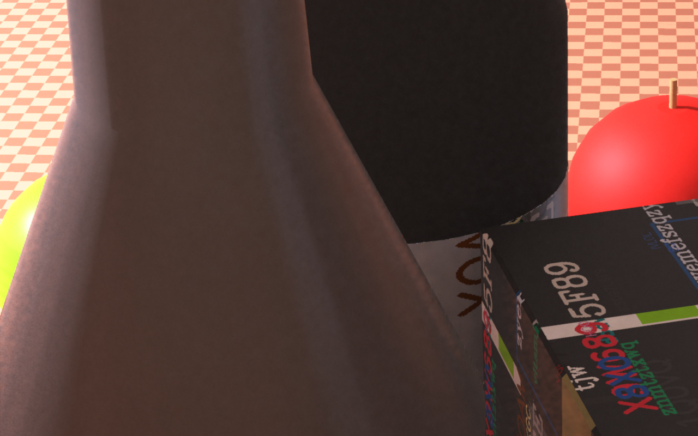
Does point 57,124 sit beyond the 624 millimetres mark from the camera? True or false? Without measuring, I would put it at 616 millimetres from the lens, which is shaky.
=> True
